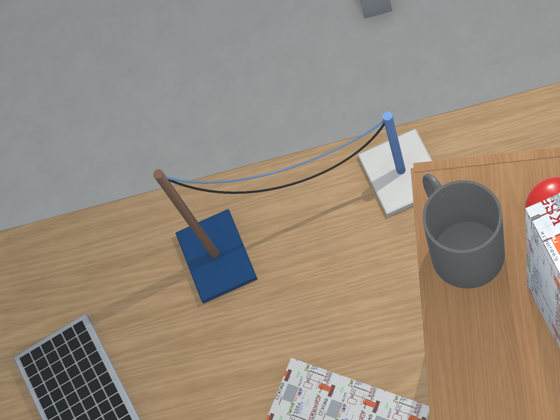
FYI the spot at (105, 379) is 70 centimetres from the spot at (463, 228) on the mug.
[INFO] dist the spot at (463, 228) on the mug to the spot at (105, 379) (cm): 70
